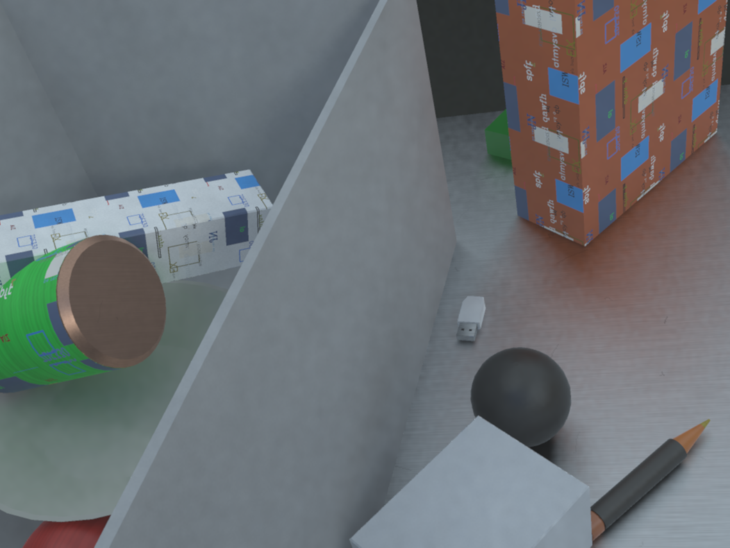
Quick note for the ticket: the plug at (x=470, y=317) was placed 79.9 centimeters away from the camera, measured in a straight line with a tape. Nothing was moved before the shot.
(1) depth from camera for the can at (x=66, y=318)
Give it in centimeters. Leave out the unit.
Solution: 60.8
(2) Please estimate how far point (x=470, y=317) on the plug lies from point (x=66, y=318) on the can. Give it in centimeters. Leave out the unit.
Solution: 36.2
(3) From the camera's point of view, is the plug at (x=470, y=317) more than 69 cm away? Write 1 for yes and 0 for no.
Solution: 1
